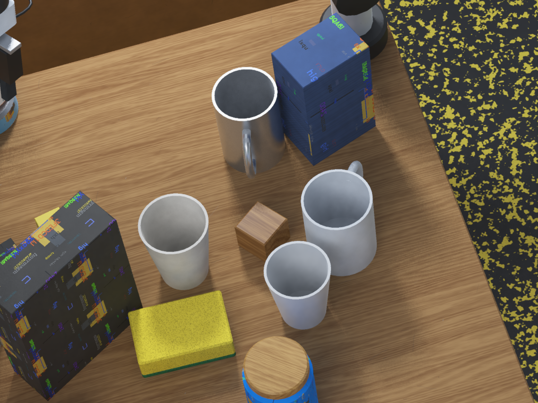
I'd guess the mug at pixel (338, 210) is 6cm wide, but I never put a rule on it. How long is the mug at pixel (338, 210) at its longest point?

It measures roughly 13cm.

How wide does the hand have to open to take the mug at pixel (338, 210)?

Looks like 8cm.

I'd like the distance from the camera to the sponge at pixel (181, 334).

It's roughly 225cm from the lens.

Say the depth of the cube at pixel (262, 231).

That's 230cm.

